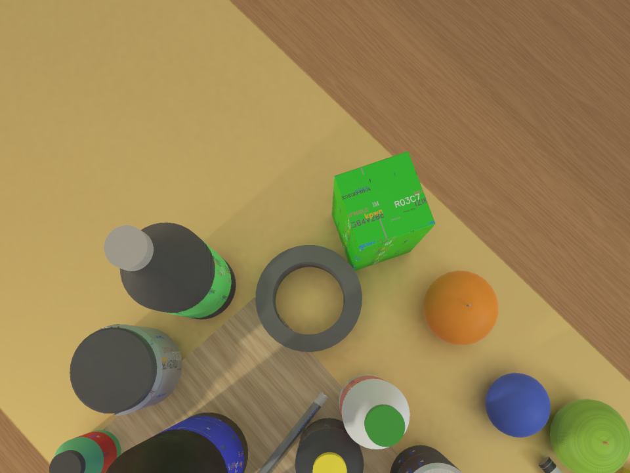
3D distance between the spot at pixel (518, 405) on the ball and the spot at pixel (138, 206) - 464 mm
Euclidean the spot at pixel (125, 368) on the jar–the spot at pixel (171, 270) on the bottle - 152 mm
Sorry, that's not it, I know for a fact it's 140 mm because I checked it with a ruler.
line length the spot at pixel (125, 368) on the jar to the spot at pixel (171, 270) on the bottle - 140 mm
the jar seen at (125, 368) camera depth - 588 mm
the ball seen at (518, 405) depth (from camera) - 629 mm
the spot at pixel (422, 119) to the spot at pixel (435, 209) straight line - 682 mm
